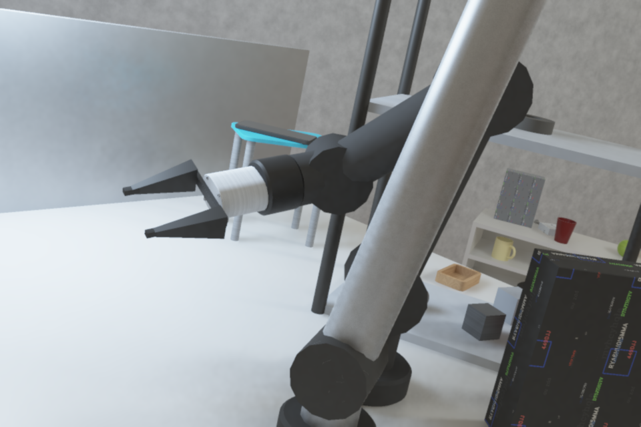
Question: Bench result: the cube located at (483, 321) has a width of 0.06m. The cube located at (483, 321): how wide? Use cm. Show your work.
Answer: Actual span ≈ 6.0 cm (as stated)
There's nothing to calculate: the width is 6.0 cm.
